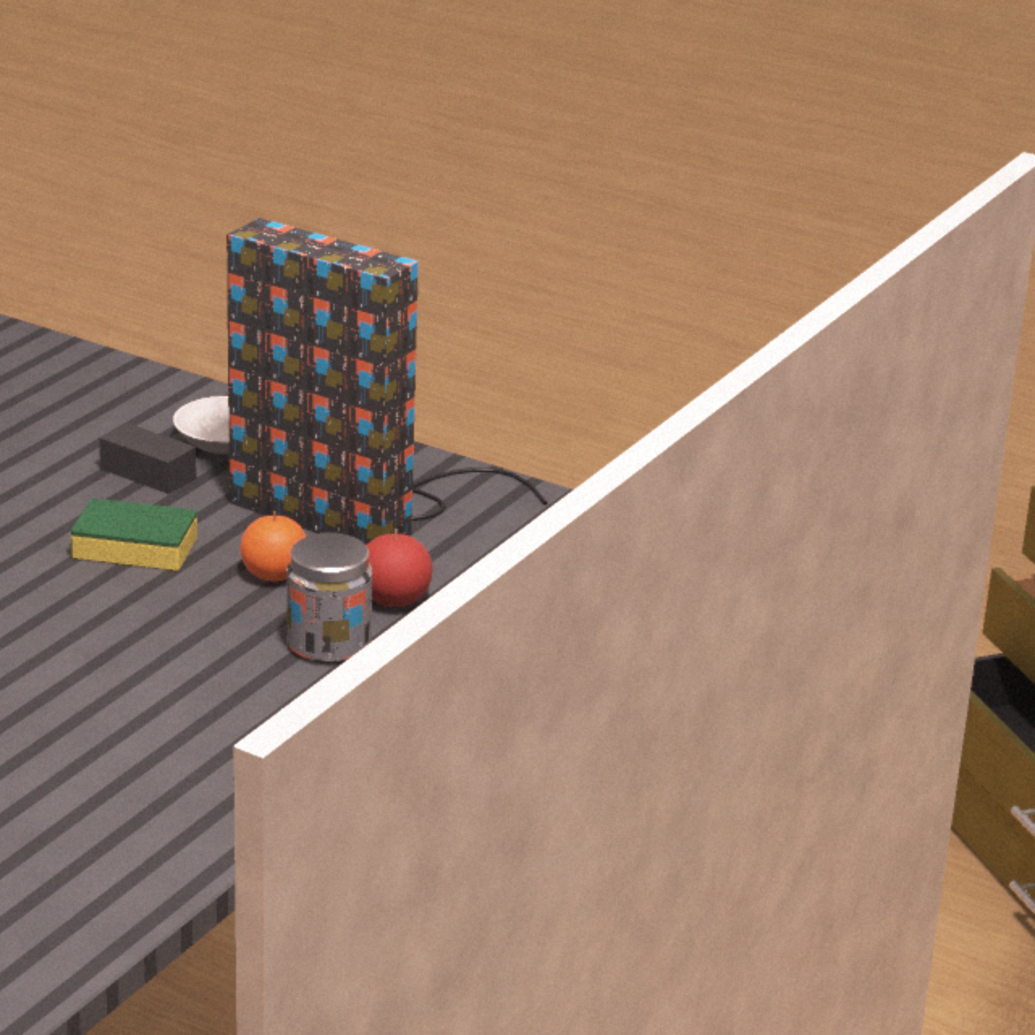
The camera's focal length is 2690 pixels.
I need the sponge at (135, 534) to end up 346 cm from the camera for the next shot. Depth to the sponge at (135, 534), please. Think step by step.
Actual size ≈ 11.8 cm
Edge pixels: (73, 527), (194, 541)
Size in the image = √((194 - 73)² + (541 - 527)²) = 122 px
Depth = focal length · actual size / size in the image = 2690 · 11.8 / 122 = 260.2 cm
